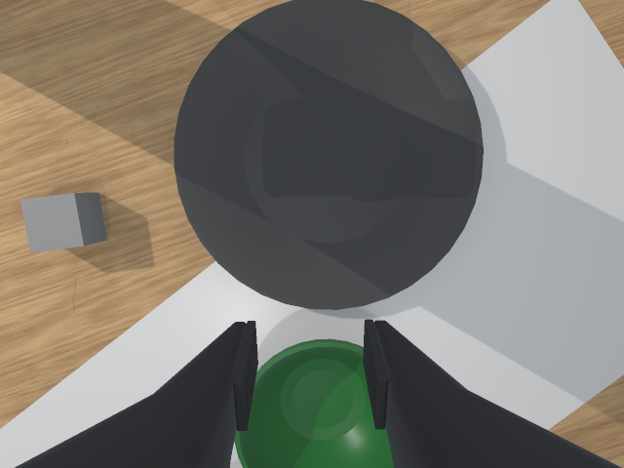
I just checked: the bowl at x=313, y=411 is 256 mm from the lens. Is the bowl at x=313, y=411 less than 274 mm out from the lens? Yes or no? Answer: Yes
